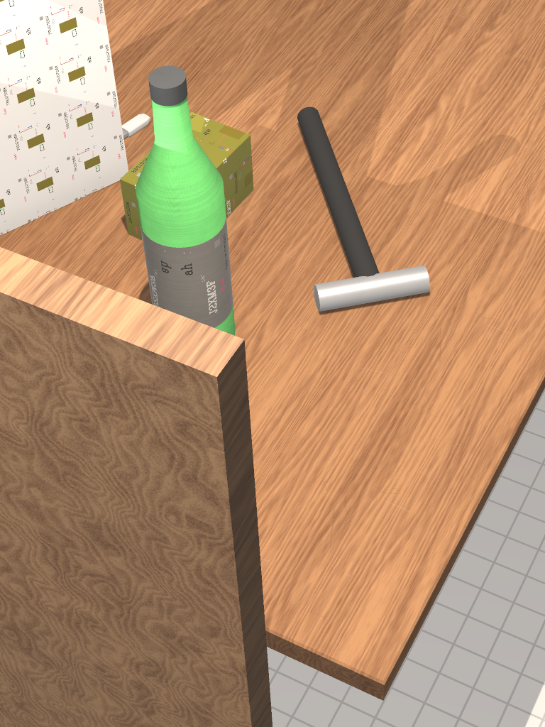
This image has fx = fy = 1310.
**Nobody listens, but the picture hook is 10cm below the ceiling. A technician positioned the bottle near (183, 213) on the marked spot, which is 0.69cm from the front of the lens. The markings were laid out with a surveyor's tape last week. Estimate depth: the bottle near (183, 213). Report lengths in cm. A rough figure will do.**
It looks closer to 111cm, so I'd double-check that 0.69cm.

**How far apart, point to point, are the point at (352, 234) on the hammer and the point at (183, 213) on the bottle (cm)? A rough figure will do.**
About 26cm apart.

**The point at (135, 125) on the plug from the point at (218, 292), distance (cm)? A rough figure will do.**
Approximately 36cm.

